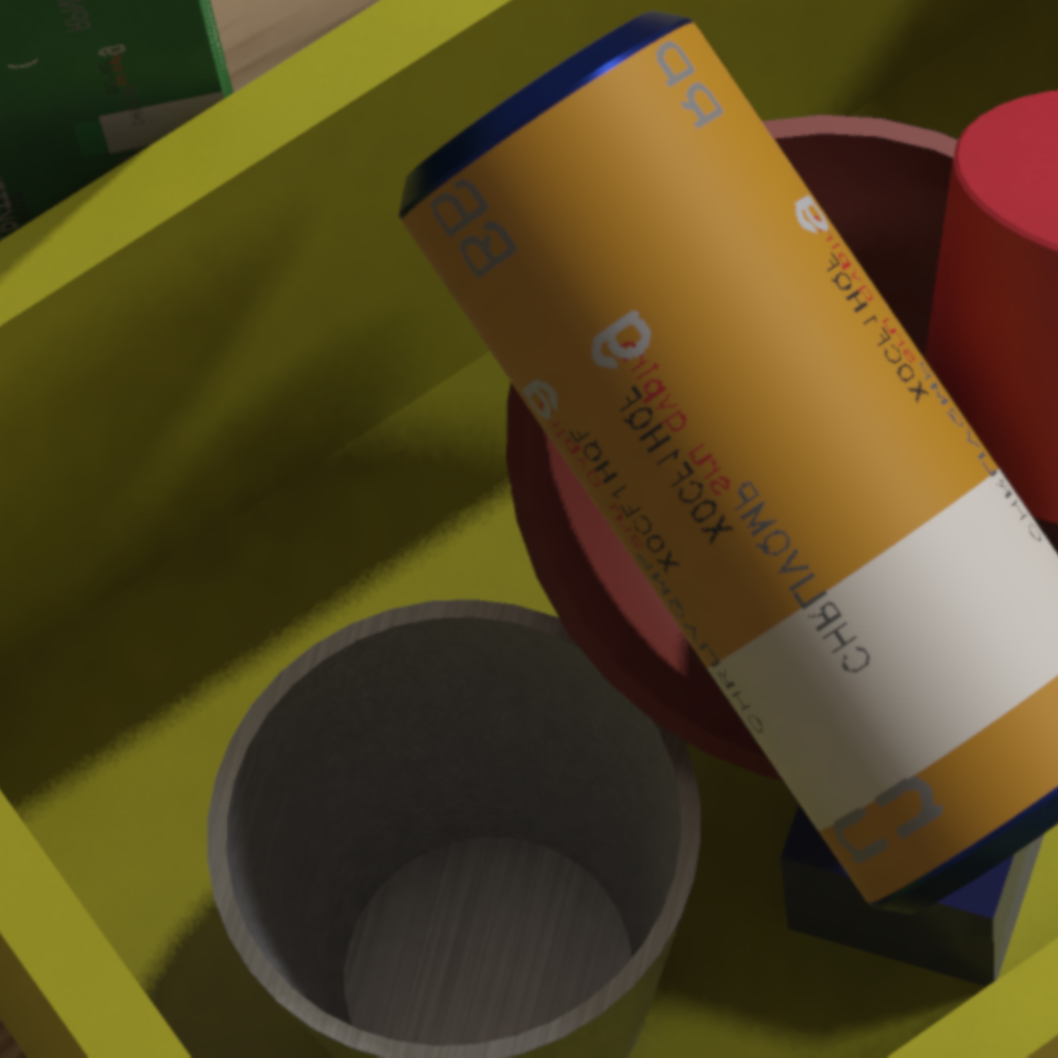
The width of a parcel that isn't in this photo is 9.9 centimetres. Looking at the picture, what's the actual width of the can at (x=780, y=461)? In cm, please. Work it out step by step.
Distance from the camera ~ 96.7 cm
Edges: (635, 562), (926, 363)
Apparent span = sqrt((926 - 635)**2 + (562 - 363)**2) = 353 px
Focal length ~ 6490 px
Real span = distance from the camera * apparent span / focal length = 96.7 * 353 / 6490 = 5.3 cm
